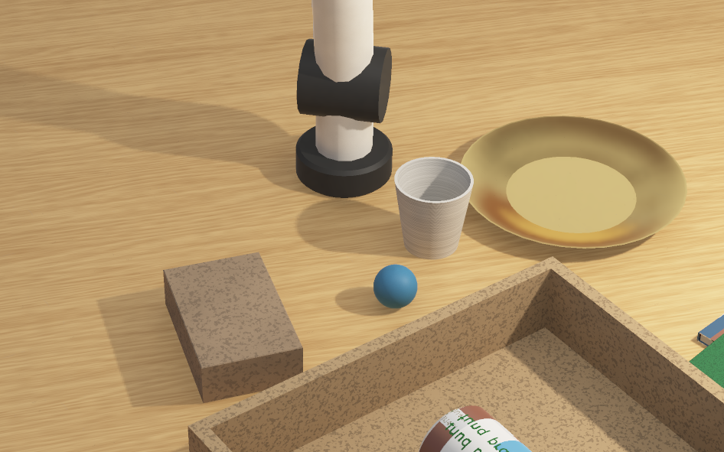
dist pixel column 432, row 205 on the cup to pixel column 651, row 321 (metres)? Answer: Looks like 0.24 m.
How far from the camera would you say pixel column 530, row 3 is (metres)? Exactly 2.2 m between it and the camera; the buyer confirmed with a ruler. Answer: It's 2.2 m, as stated.
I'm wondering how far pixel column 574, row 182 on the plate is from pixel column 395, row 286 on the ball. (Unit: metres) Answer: 0.29 m
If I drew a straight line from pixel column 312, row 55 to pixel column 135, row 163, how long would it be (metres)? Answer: I get 0.24 m.
